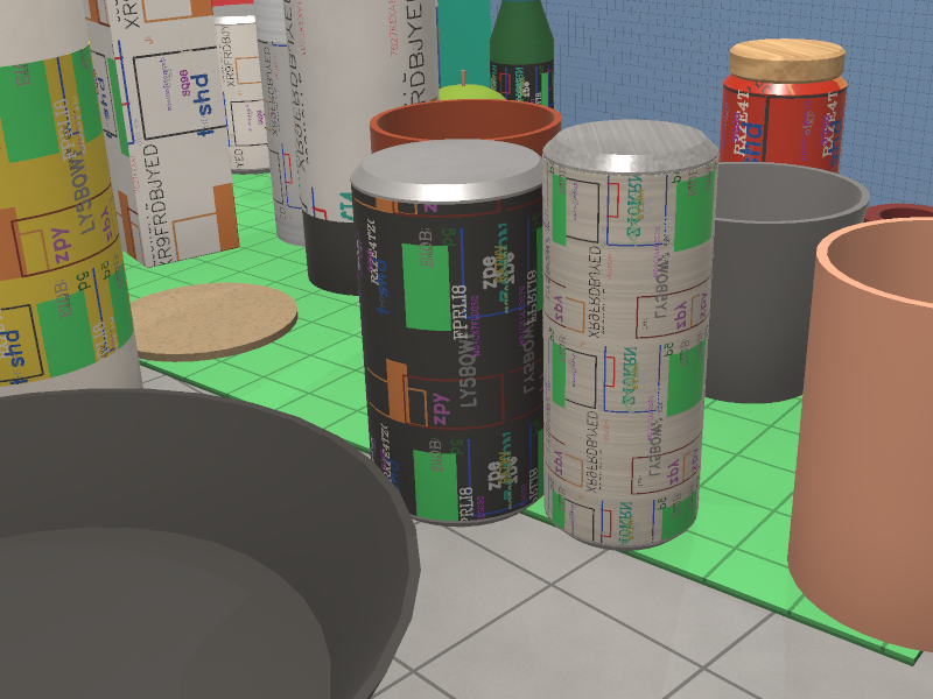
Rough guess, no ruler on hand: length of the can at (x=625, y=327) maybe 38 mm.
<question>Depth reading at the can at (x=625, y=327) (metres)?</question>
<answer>The scene depth at the can at (x=625, y=327) is 0.352 meters.</answer>
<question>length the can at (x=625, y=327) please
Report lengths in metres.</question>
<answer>The longest visible dimension of the can at (x=625, y=327) is 0.138 meters.</answer>
